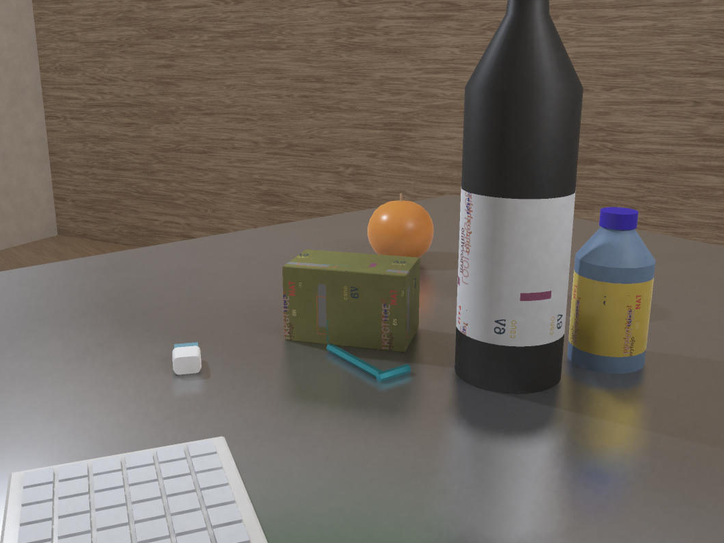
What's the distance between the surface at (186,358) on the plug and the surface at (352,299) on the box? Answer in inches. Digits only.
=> 6
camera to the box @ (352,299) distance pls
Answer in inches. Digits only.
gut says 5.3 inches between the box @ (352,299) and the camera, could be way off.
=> 26.5
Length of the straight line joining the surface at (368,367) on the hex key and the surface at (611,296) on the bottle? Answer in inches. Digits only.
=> 8.1
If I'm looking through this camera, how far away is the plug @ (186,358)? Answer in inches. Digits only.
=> 24.5
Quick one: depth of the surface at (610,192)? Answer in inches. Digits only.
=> 118.1
